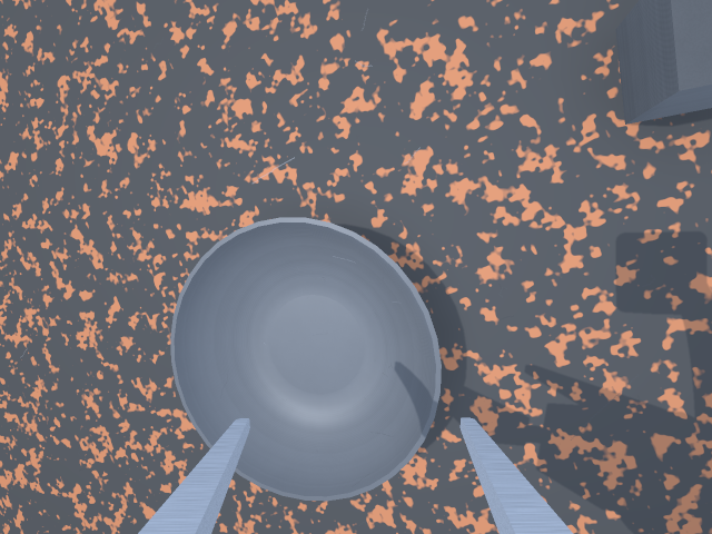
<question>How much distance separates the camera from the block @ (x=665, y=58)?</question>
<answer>172 mm</answer>
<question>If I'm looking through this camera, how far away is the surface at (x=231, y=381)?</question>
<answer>281 mm</answer>
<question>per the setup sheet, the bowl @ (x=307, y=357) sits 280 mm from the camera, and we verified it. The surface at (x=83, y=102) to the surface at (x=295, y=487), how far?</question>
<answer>347 mm</answer>
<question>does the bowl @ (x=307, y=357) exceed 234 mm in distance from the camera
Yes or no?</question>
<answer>yes</answer>
